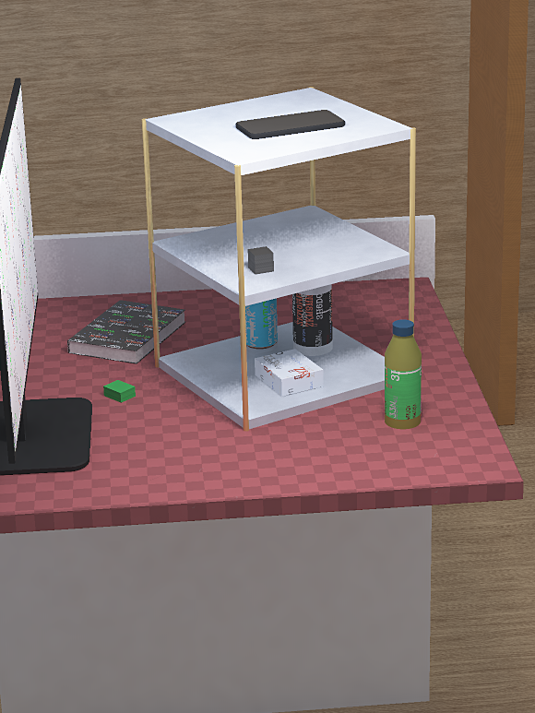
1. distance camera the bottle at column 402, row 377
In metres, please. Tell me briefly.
About 2.5 m.
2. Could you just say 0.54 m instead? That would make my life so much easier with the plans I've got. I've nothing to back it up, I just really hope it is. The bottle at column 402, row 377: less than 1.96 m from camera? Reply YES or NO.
NO
